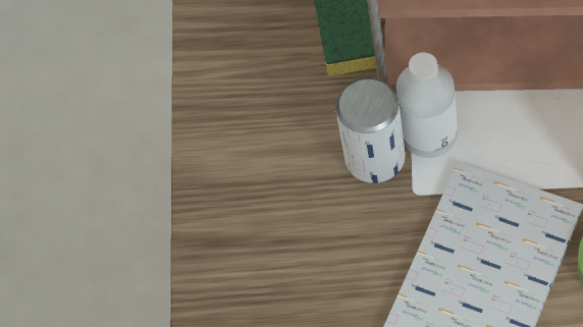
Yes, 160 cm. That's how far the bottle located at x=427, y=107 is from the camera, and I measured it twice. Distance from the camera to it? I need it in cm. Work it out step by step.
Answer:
Distance = 160.0 cm, as given
So the depth is 160.0 cm.
